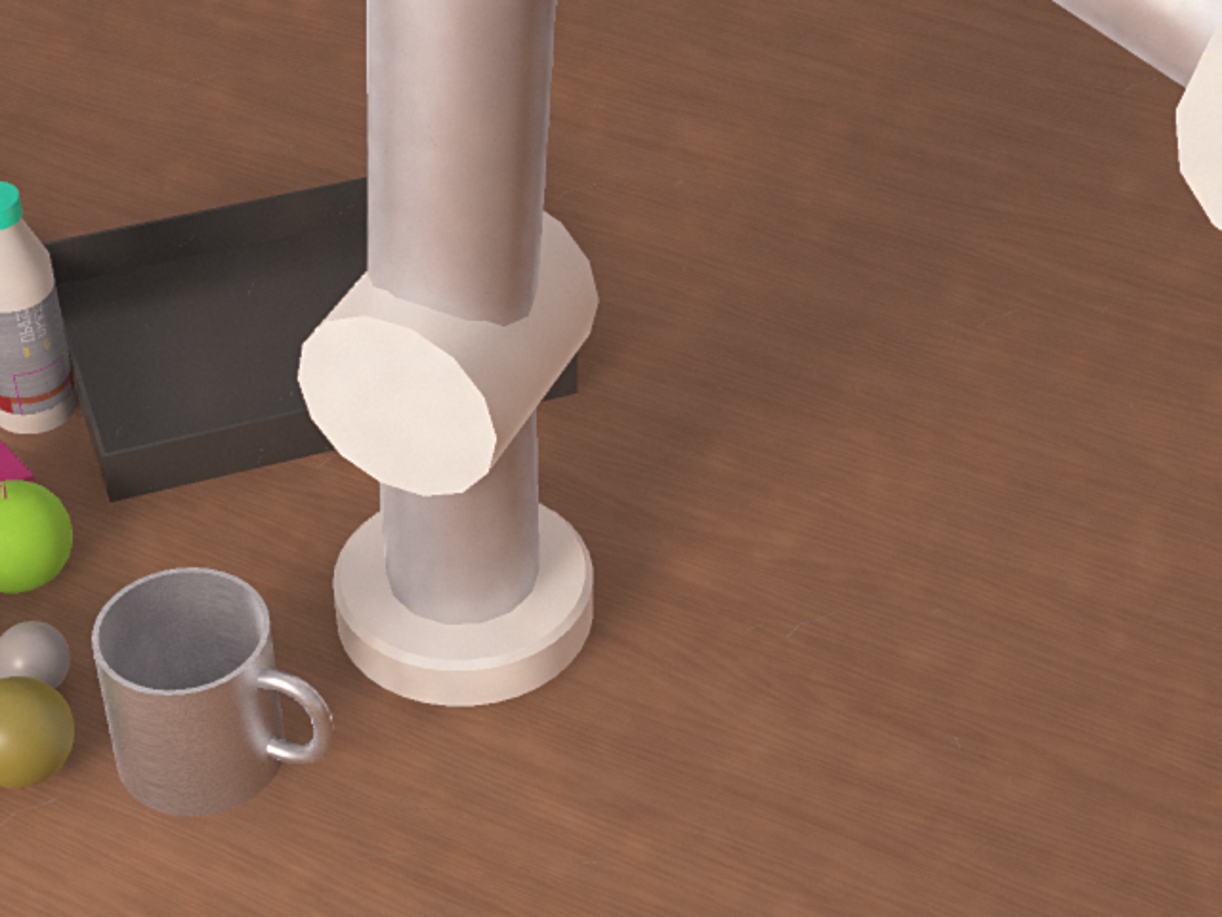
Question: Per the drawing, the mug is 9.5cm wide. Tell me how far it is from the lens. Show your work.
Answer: Physical size = 9.5 cm (as stated)
Edges: (112, 737), (272, 644)
Size in the image = sqrt((272 - 112)**2 + (737 - 644)**2) = 185 px
Focal length ~ 2350 px
Distance from the camera = focal length * physical size / size in the image = 2350 * 9.5 / 185 = 120.7 cm
